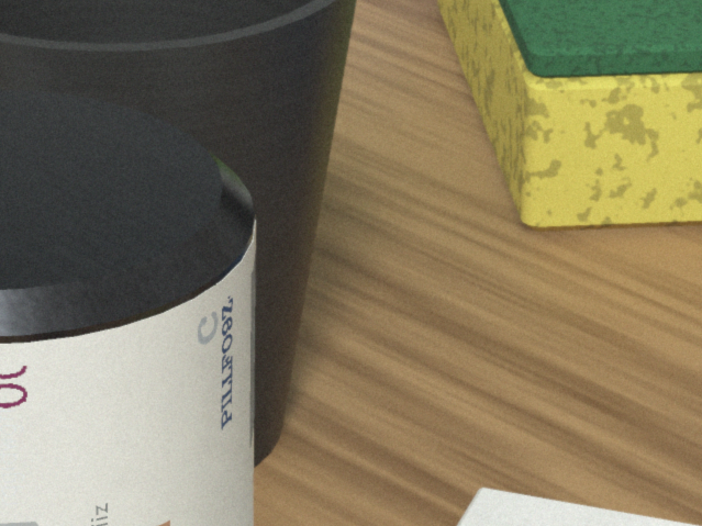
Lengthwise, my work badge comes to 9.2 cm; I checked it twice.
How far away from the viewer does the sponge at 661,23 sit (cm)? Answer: Around 75.6 cm.
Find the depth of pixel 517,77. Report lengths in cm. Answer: Around 75.9 cm.
